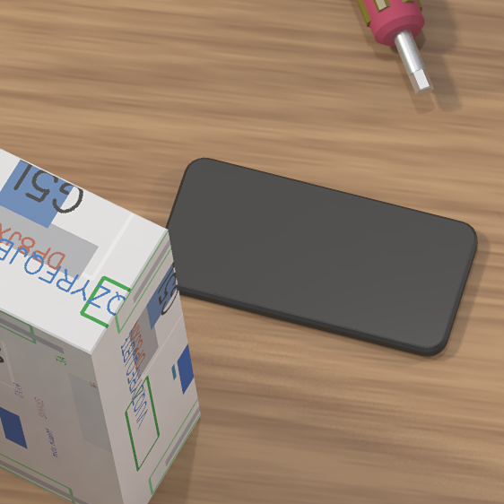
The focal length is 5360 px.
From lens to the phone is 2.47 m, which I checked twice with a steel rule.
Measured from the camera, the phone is 2.47 m away.
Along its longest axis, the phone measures 0.14 m.
